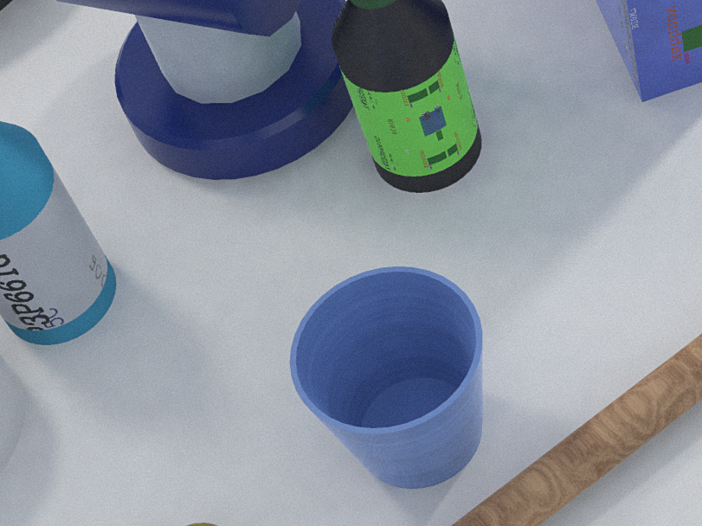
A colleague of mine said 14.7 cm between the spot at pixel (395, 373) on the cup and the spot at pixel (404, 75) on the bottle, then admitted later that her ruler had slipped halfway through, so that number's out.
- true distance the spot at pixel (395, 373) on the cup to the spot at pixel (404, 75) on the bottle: 15 cm.
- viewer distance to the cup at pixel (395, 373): 90.1 cm.
